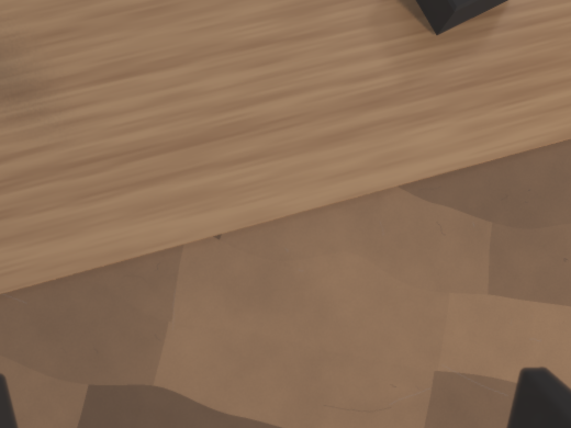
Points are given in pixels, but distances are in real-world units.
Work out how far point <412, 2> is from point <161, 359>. 23.7 cm
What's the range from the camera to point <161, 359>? 21.4 cm
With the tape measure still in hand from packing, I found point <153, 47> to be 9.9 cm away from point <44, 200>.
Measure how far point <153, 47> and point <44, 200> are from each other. 9.9 cm
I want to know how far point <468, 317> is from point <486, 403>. 4.5 cm
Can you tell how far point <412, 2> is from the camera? 25.7 cm
